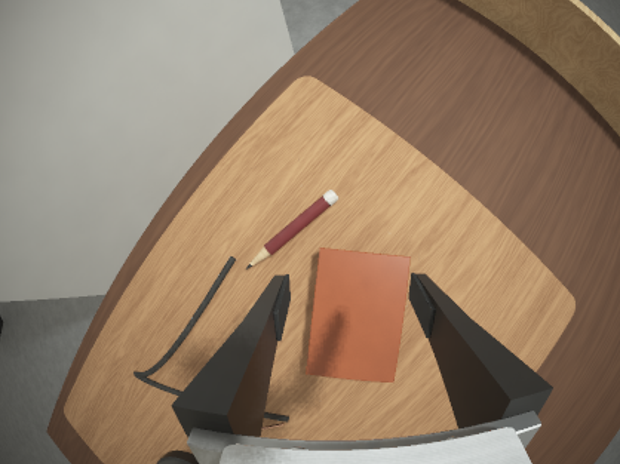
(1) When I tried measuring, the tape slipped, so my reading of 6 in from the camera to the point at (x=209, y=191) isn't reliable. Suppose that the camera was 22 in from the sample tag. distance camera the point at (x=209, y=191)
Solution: 12 in.
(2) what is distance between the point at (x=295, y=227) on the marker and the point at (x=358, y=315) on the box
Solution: 4 in.
